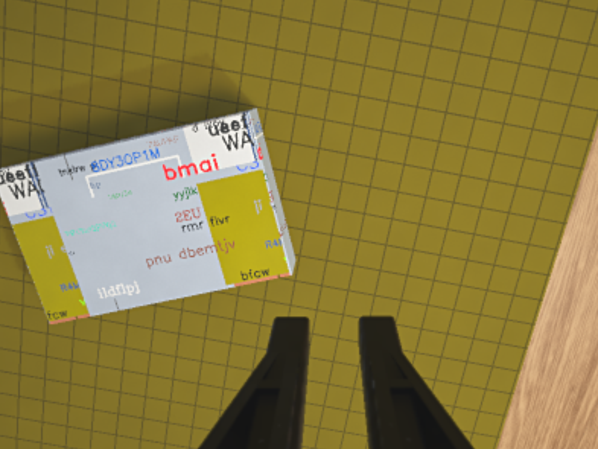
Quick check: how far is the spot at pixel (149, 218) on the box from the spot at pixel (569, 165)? Straight line: 234 mm.
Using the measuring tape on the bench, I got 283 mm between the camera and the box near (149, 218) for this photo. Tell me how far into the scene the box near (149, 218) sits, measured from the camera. Using the given value, 283 mm.
